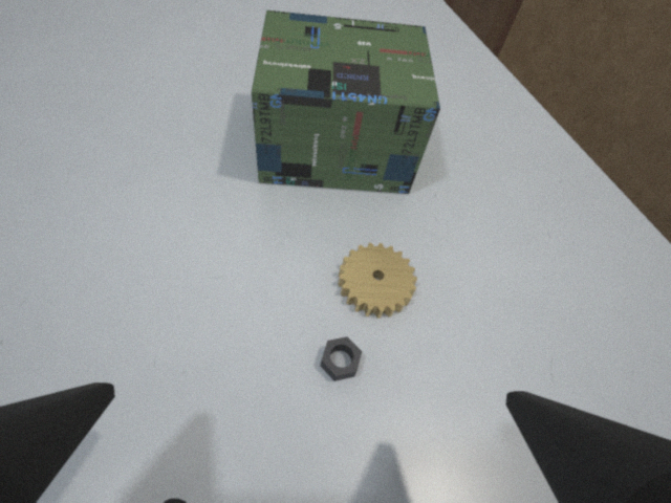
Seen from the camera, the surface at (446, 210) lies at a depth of 0.247 m.
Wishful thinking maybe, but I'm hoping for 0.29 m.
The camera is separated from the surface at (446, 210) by 0.247 m.
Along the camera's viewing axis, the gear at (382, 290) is 0.204 m out.
